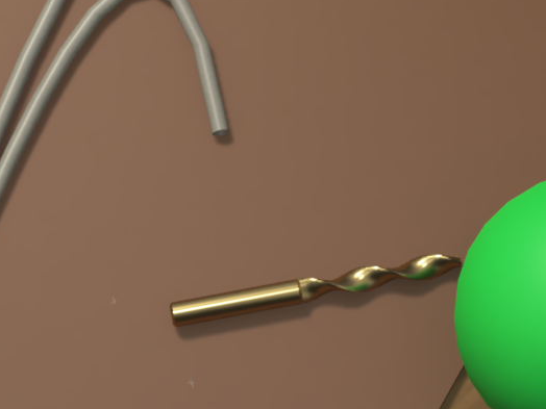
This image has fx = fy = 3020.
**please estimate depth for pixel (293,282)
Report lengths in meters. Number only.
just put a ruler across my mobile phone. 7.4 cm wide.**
0.736

